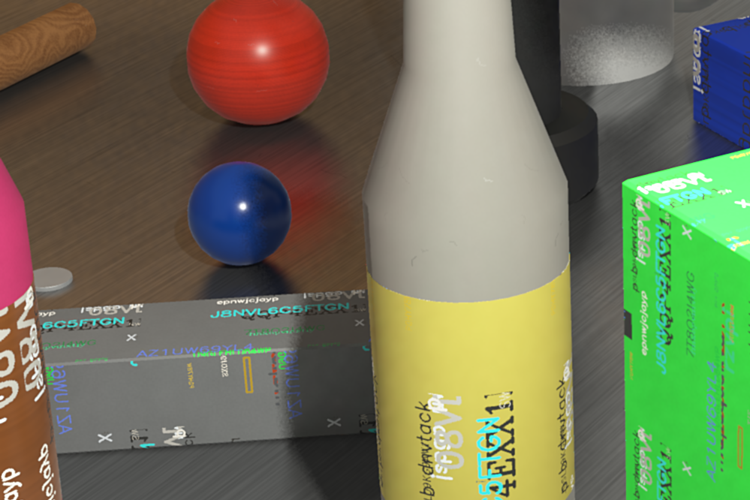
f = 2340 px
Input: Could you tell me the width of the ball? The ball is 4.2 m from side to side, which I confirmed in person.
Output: That 4.2 m doesn't fit this picture. I'd estimate 4.2 cm.
